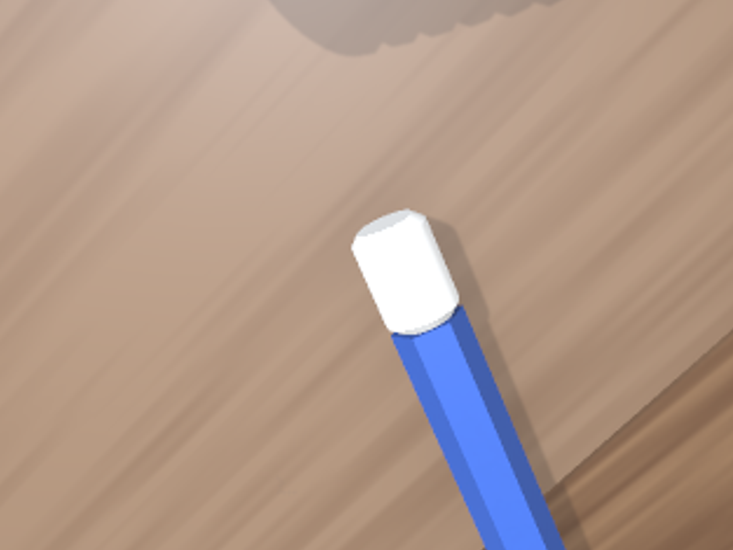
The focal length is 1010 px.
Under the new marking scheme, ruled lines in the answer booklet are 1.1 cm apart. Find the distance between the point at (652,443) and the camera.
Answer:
~11.1 cm
